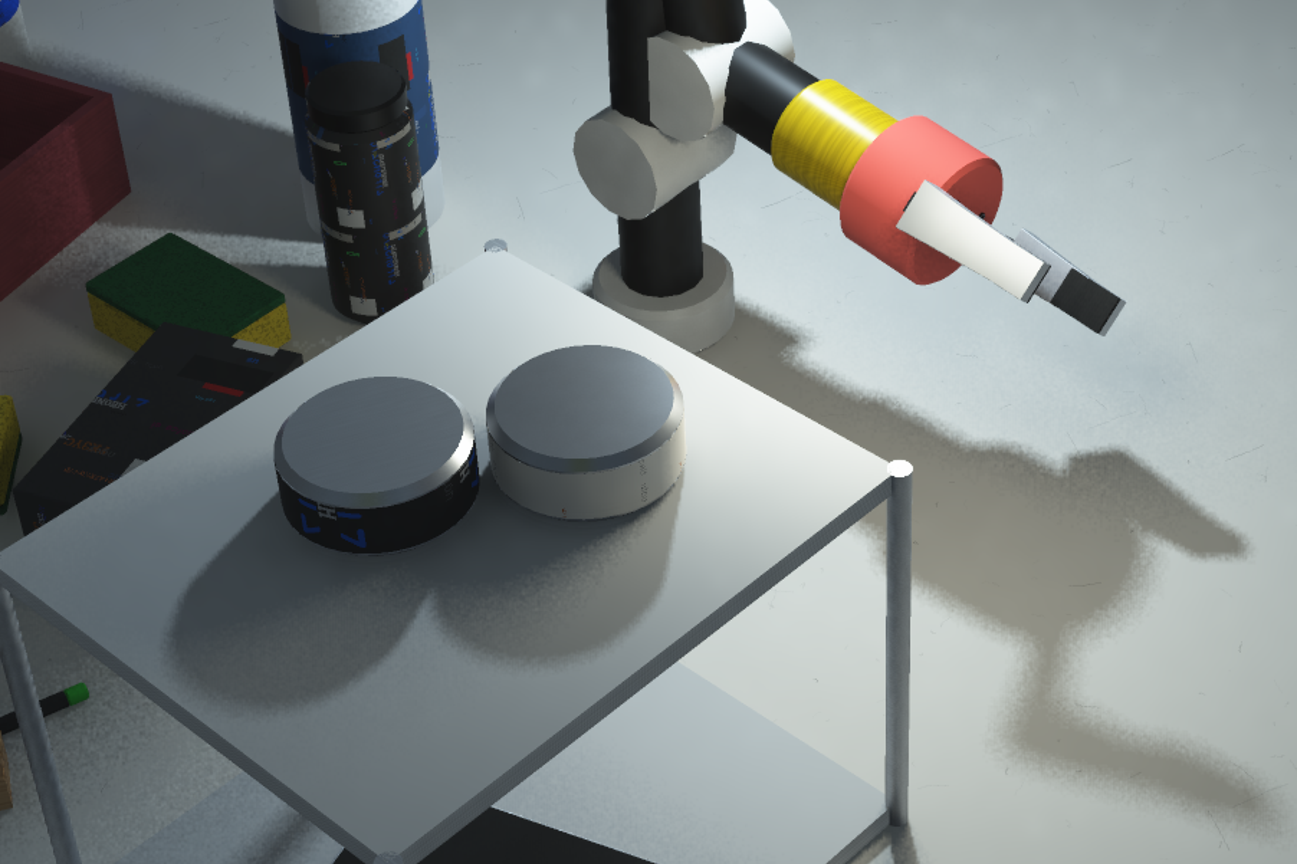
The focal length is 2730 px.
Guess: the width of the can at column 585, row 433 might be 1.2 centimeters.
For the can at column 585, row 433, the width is 8.3 centimeters.
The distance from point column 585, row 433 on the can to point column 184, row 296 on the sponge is 53 centimeters.
